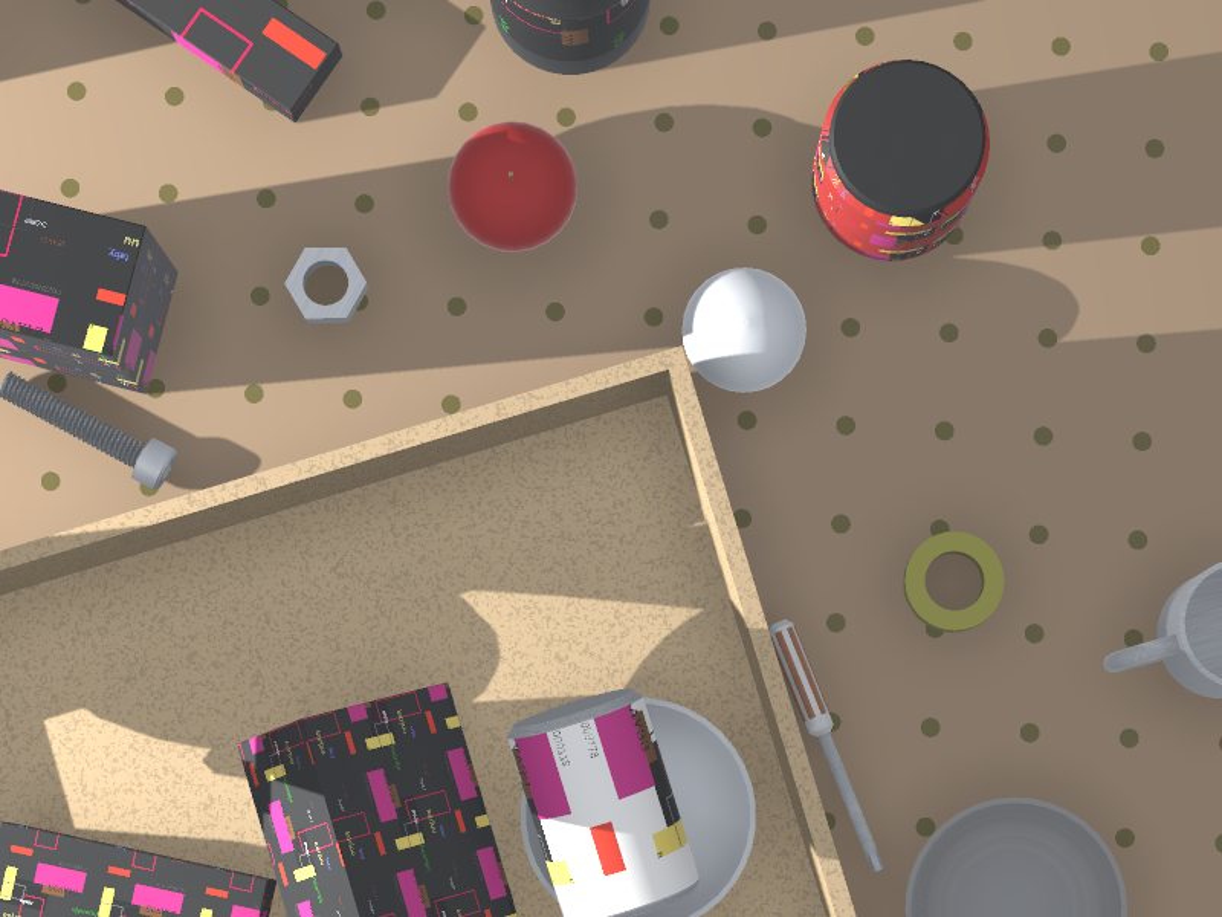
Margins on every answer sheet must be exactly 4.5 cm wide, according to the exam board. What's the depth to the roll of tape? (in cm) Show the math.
Real size ≈ 5.4 cm
Opposite edges: (918, 617), (989, 546)
Size in the image = sqrt((989 - 918)^2 + (617 - 546)^2) = 100 px
Focal length ≈ 4590 px
Depth = focal length * real size / size in the image = 4590 * 5.4 / 100 = 247.9 cm
